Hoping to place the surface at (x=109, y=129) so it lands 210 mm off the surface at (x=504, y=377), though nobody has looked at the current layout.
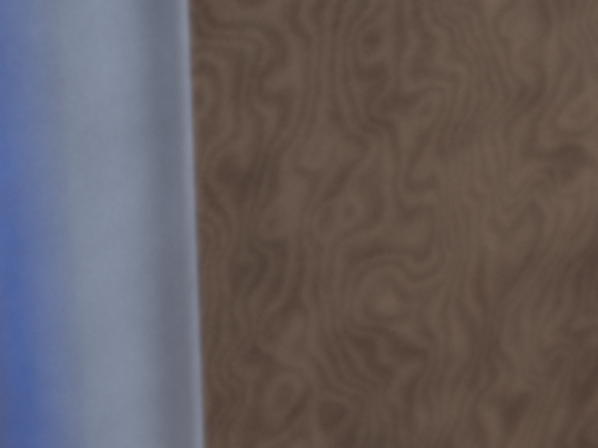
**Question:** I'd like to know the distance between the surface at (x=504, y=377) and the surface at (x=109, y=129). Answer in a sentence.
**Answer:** The distance is about 265 mm.

